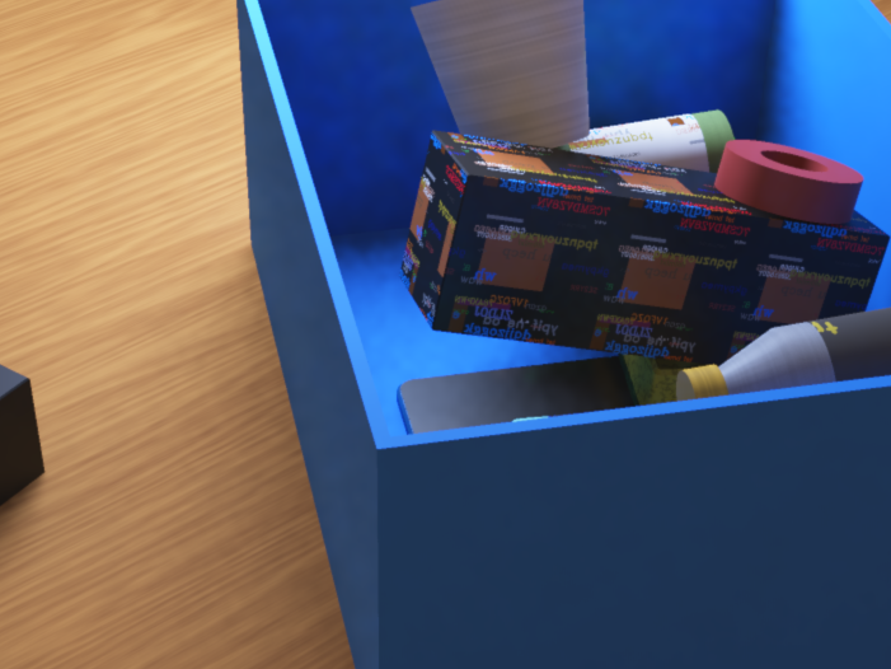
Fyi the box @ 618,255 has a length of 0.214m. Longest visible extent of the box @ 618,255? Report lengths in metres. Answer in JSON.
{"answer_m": 0.214}

